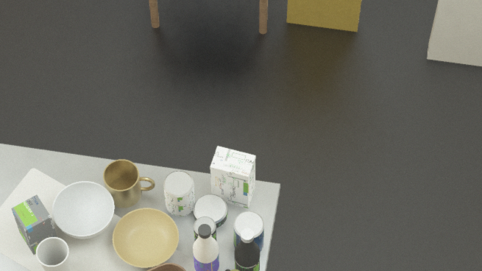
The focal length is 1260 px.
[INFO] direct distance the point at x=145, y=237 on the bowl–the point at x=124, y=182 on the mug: 0.17 m
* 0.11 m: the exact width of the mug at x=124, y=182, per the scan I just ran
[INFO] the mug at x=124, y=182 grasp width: 0.11 m
